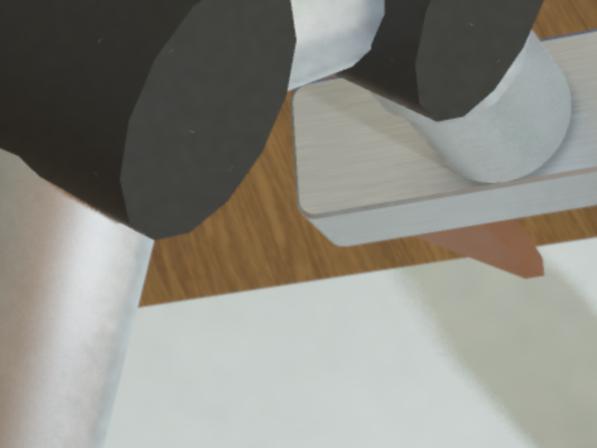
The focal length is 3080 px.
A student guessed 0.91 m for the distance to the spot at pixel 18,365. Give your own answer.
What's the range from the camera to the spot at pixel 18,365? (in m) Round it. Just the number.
0.78
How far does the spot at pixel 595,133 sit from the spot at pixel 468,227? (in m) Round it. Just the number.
0.09
